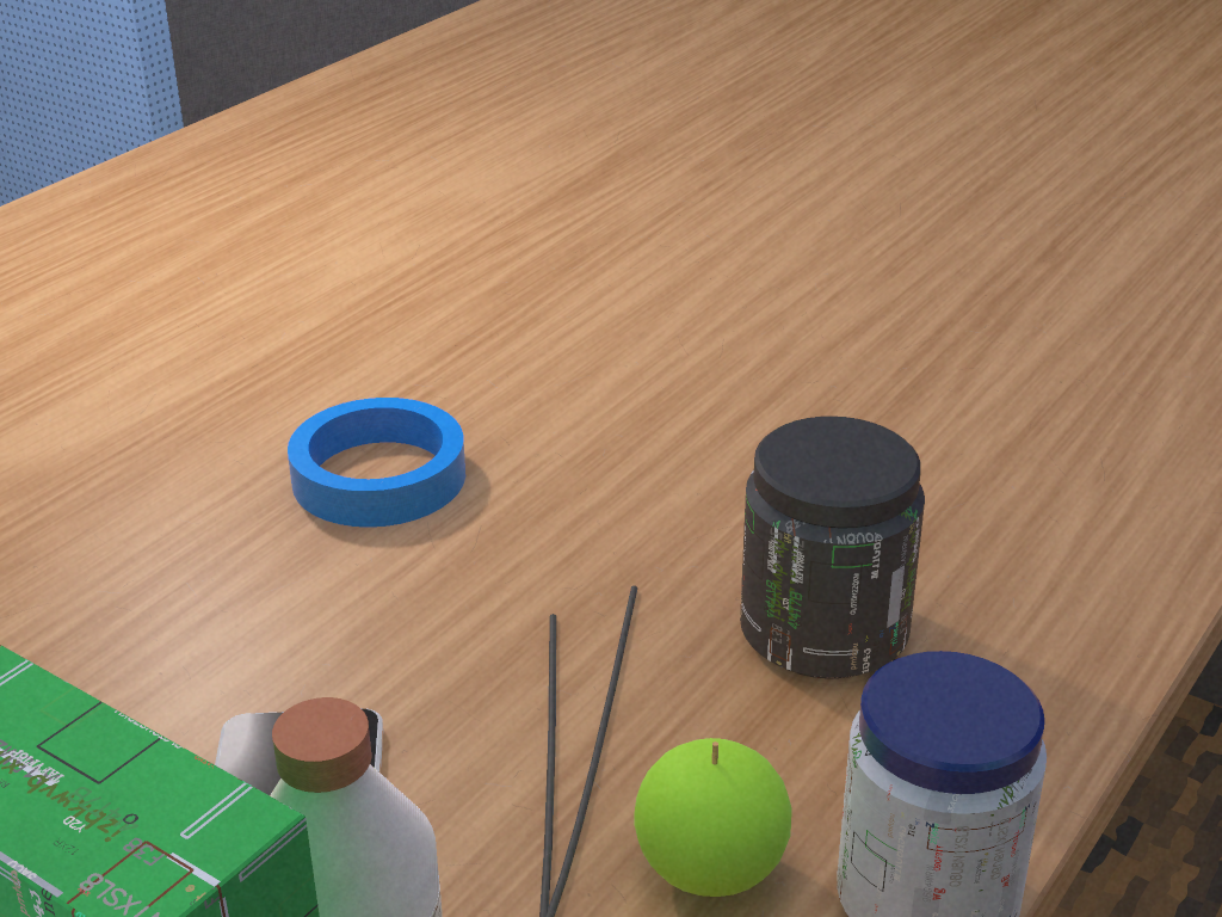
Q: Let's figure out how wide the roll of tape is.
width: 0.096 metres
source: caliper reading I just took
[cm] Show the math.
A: Actual size = 9.6 cm, as given
No estimate is needed, so the answer is 9.6 cm.
